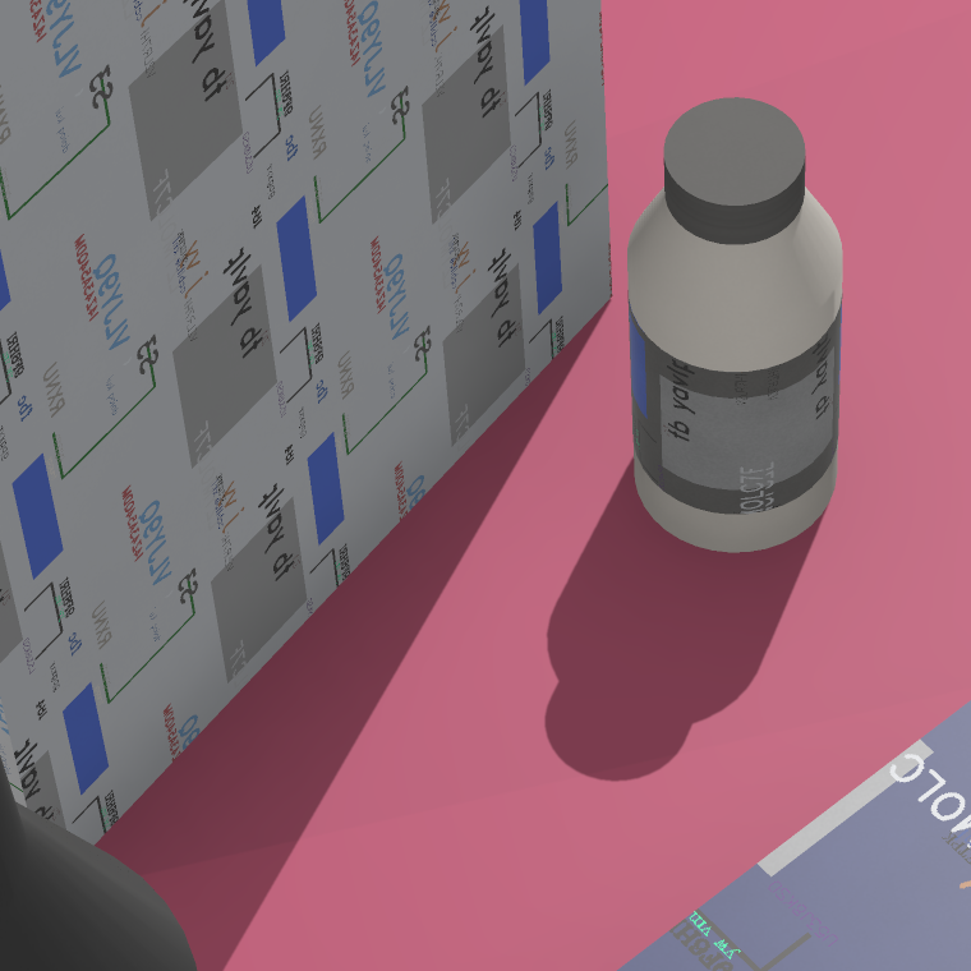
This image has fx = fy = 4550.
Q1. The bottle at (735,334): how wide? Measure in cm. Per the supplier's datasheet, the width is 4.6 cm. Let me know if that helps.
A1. 4.6

